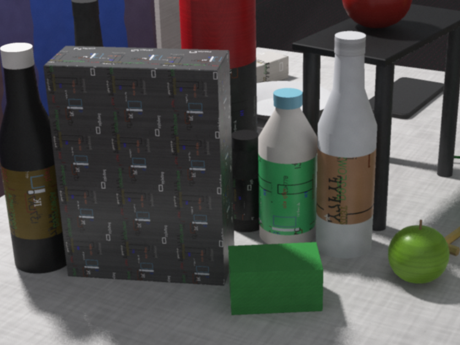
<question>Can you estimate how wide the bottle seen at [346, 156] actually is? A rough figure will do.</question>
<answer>Looks like 6 cm.</answer>
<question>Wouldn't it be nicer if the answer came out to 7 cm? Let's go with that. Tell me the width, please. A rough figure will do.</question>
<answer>6 cm, roughly.</answer>
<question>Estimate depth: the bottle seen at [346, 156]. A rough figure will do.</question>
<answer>Its depth is about 94 cm.</answer>
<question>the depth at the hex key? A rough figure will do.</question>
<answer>102 cm or so.</answer>
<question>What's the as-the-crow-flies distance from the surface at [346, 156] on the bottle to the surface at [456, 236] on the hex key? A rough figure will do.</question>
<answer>About 17 cm, straight-line.</answer>
